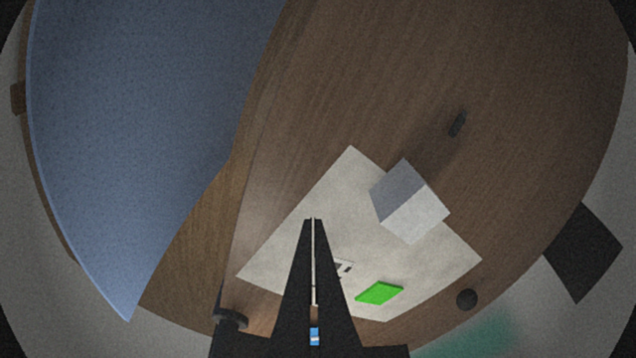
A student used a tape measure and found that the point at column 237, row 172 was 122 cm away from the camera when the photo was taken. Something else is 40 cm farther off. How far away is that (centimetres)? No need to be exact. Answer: 162 cm
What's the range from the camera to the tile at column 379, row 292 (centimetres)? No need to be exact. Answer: 33 cm
